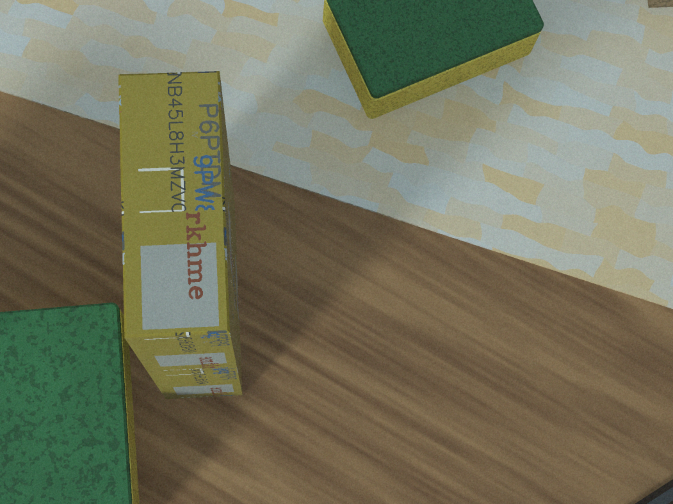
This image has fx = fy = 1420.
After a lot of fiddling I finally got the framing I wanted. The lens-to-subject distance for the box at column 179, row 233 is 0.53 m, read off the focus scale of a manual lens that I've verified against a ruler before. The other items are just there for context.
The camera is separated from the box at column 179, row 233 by 0.53 m.
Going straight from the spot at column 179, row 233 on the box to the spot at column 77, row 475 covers 0.186 m.
